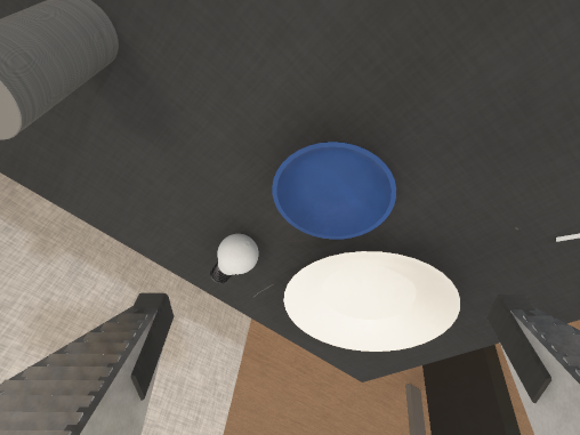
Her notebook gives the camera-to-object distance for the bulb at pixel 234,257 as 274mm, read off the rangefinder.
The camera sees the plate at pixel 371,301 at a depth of 329mm.
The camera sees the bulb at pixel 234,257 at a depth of 274mm.
